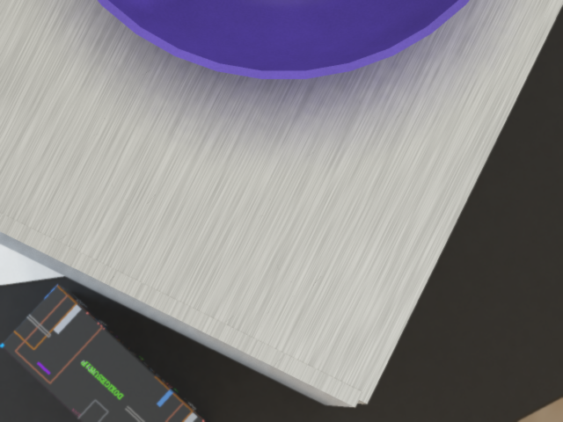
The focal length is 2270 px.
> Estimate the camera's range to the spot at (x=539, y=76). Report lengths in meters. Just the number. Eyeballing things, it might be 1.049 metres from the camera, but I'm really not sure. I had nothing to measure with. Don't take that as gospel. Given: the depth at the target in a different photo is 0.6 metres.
1.422
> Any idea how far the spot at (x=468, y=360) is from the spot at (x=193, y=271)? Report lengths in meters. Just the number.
0.569
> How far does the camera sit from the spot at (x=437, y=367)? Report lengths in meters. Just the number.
1.407
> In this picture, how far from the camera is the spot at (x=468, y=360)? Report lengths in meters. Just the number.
1.407
